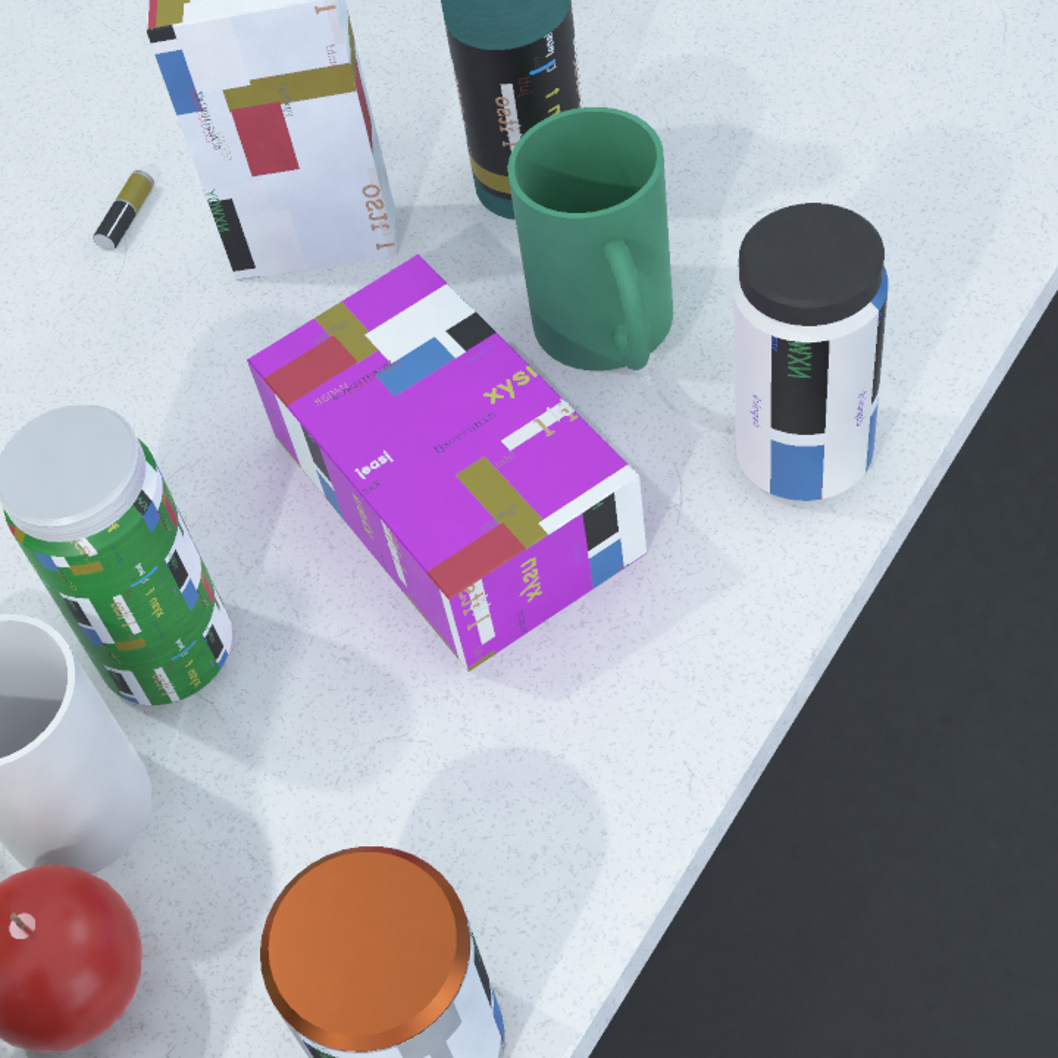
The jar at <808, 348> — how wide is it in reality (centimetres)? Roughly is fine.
6 cm.
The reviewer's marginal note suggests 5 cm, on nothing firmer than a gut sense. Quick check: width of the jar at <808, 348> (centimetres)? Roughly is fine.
6 cm.
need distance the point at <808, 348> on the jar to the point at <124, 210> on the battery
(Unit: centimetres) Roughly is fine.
42 cm.
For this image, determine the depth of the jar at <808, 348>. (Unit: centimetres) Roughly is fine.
70 cm.
